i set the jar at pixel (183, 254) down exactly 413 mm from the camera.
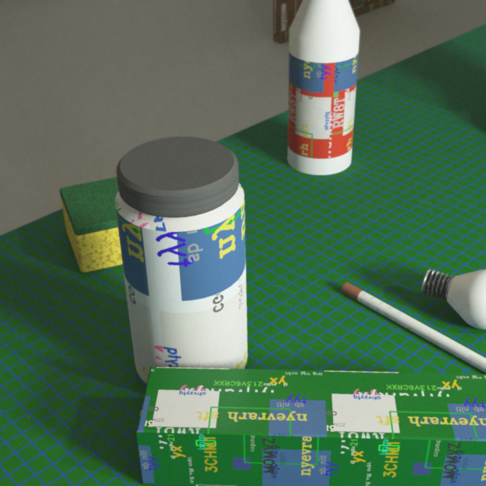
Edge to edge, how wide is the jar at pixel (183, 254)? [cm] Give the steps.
Depth: about 41.3 cm (as stated)
Opposite edges: (122, 264), (245, 249)
Apparent size = sqrt((245 - 122)^2 + (264 - 249)^2) = 124 px
Focal length: about 800 px
Real size = depth * apparent size / focal length = 41.3 * 124 / 800 = 6.4 cm
